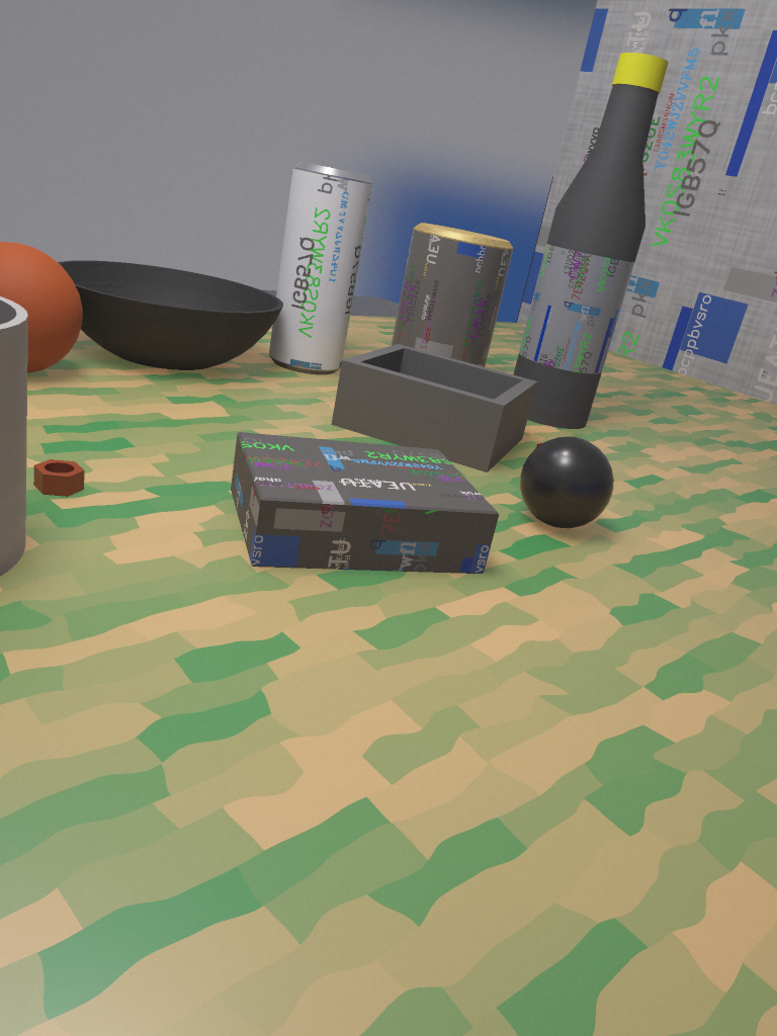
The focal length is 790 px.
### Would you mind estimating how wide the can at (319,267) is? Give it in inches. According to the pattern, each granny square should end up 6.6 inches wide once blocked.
About 2 inches

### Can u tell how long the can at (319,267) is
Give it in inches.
About 5.2 inches

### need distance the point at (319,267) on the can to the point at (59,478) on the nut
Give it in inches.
About 11 inches

